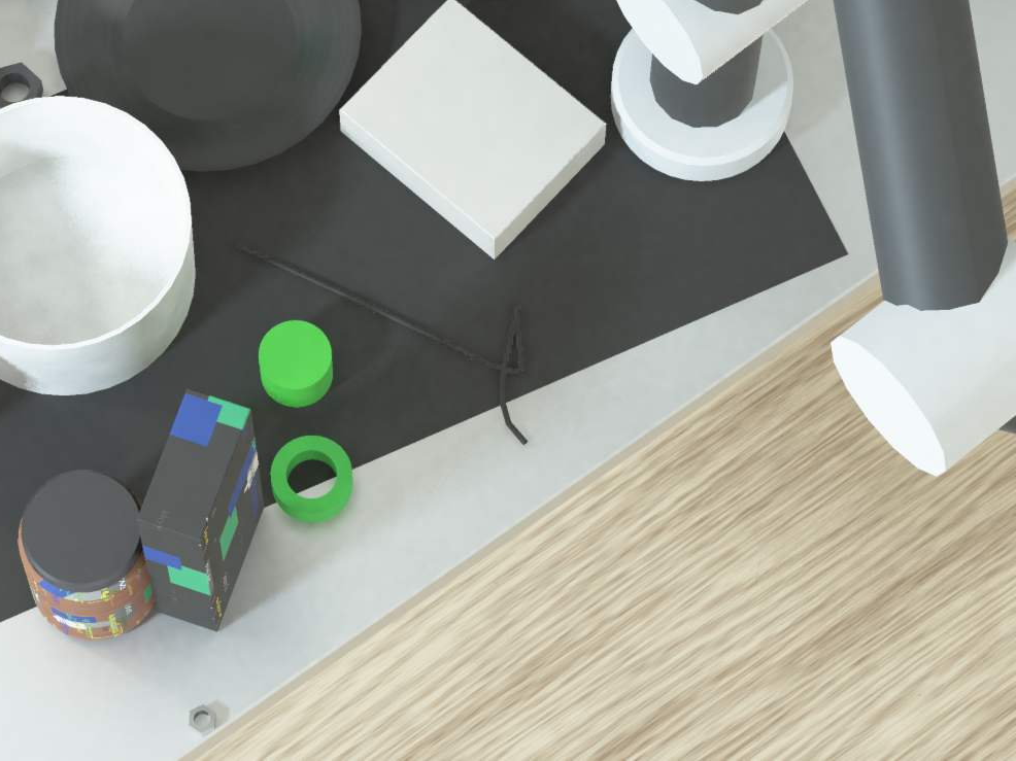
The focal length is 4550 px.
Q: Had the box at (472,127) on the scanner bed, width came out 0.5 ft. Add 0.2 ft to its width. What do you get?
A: 0.7 ft
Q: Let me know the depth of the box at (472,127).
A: Approx. 10.5 ft
